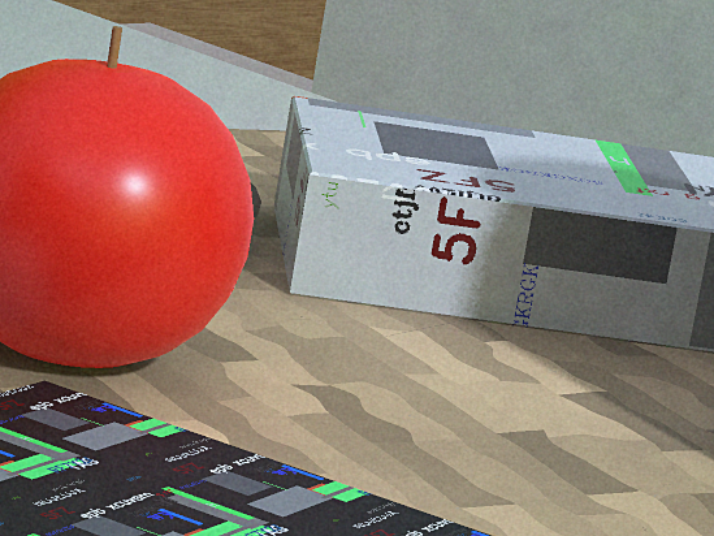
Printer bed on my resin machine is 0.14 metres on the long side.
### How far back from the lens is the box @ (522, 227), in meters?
0.963 m

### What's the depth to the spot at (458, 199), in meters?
0.96 m

